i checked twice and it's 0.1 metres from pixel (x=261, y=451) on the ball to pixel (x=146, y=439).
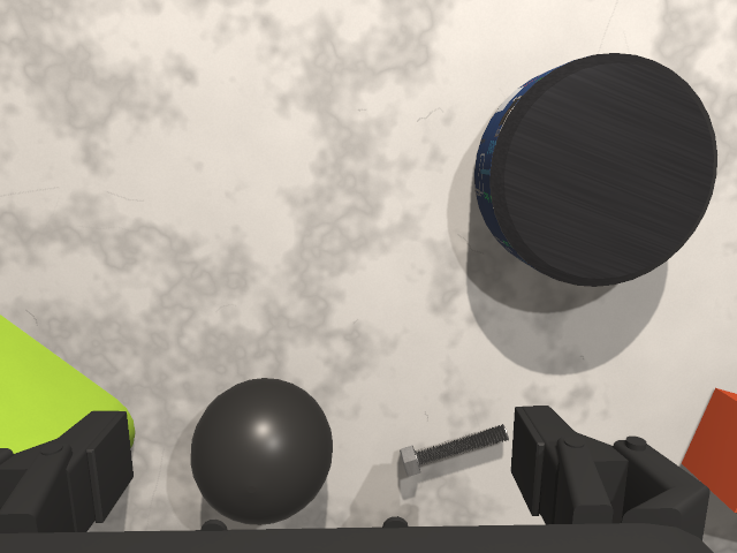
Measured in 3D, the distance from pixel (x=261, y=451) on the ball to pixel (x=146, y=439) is 0.1 metres.
